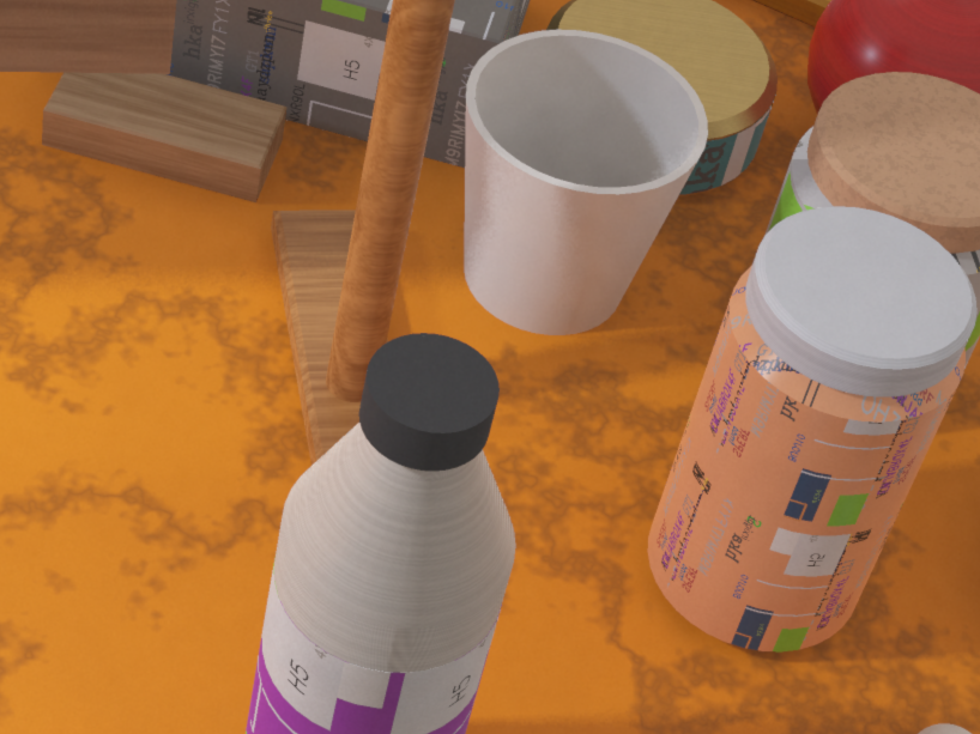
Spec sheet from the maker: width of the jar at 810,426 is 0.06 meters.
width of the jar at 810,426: 0.06 meters
